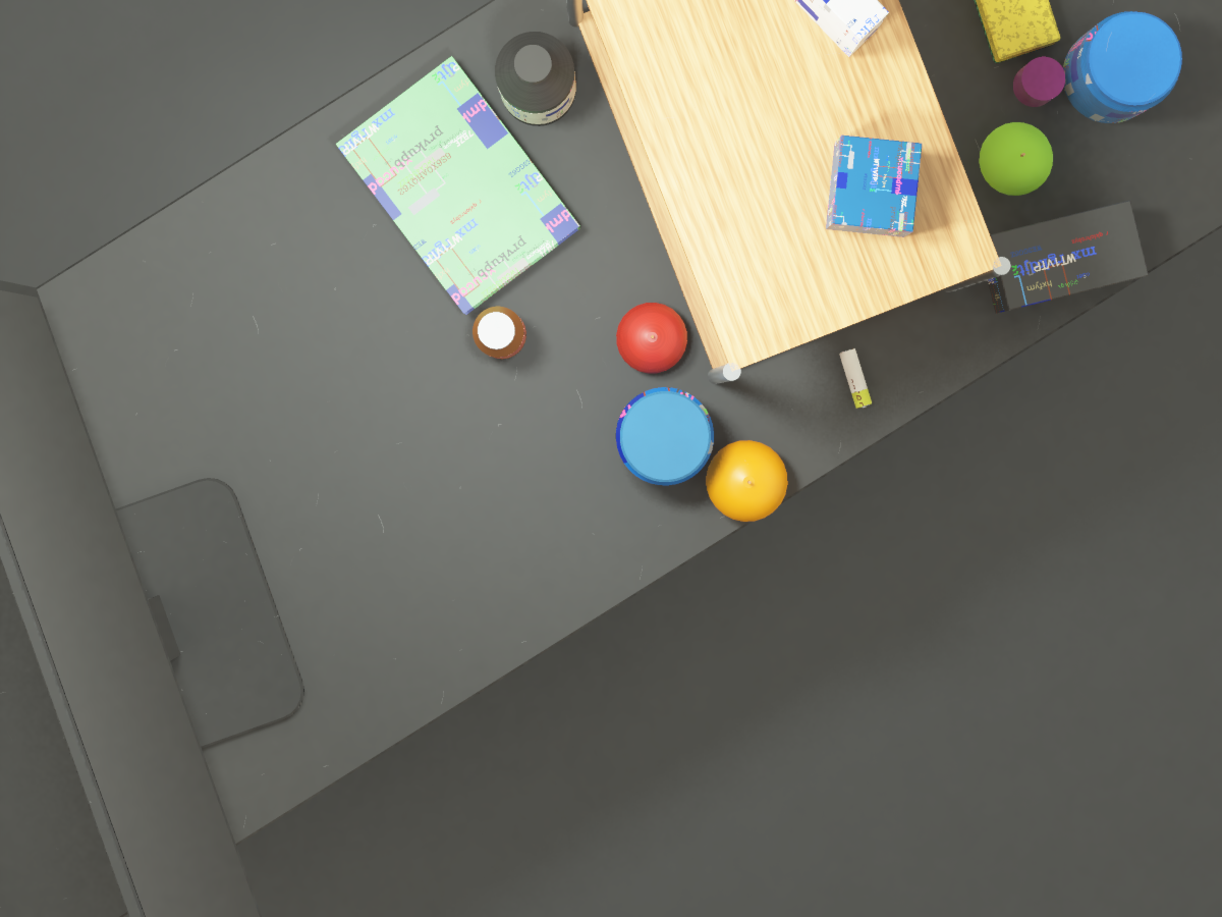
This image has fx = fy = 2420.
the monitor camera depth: 1.9 m.
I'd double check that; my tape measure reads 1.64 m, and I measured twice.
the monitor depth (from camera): 1.64 m.
